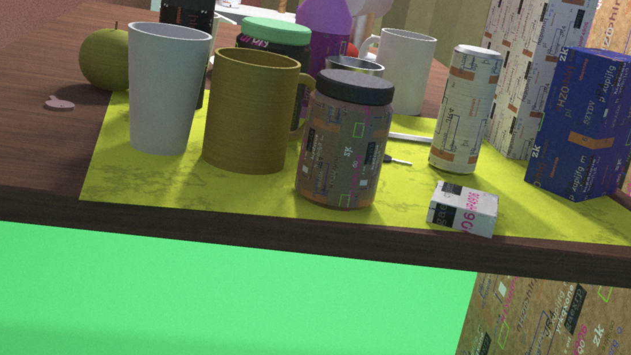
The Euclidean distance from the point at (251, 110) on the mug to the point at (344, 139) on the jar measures 10 centimetres.
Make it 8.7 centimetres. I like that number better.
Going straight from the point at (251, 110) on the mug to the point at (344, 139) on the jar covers 10 centimetres.
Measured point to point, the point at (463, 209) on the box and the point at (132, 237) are 189 centimetres apart.
